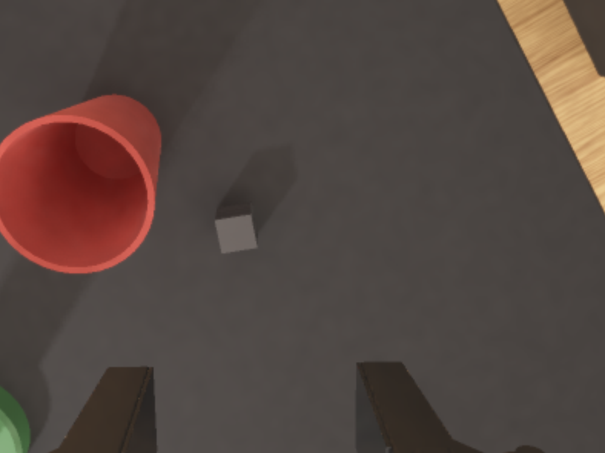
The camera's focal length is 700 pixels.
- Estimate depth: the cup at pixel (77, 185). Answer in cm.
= 37.7
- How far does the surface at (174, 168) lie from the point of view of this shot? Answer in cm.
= 40.4
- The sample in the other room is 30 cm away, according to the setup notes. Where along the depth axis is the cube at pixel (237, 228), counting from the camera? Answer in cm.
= 39.8
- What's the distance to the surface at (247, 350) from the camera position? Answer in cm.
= 45.2
